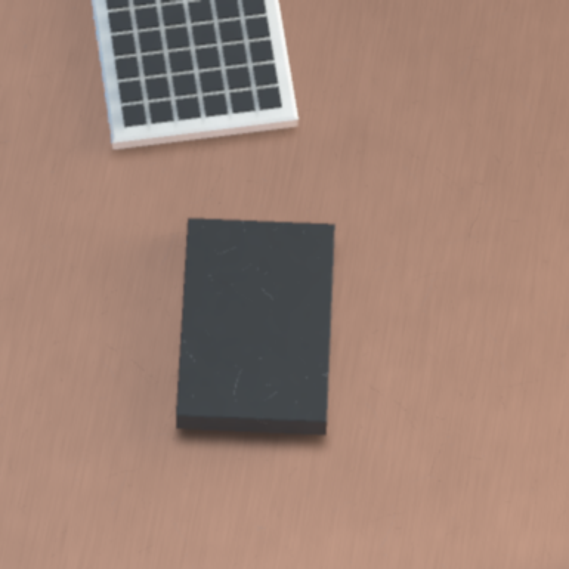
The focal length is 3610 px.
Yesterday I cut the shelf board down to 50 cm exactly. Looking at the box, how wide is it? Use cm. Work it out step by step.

Depth ≈ 243.1 cm
Edges: (182, 323), (330, 329)
Apparent size = √((330 - 182)² + (329 - 323)²) = 148 px
True size = depth × apparent size / focal length = 243.1 × 148 / 3610 = 10.0 cm
